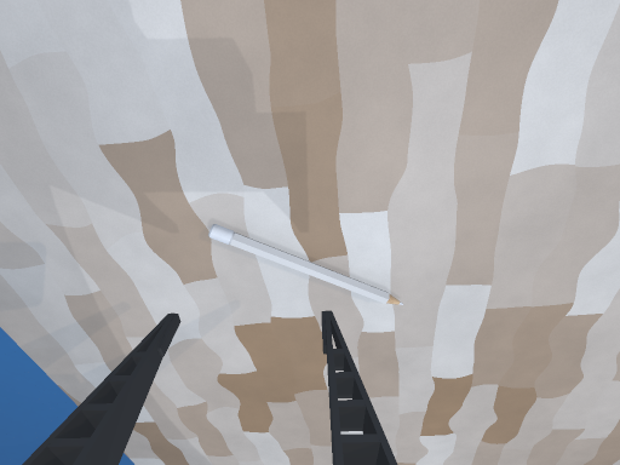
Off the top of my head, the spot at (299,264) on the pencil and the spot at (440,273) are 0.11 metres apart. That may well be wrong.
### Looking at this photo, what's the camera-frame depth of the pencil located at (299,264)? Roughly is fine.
about 0.18 metres

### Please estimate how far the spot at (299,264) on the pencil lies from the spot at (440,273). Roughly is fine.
about 0.09 metres

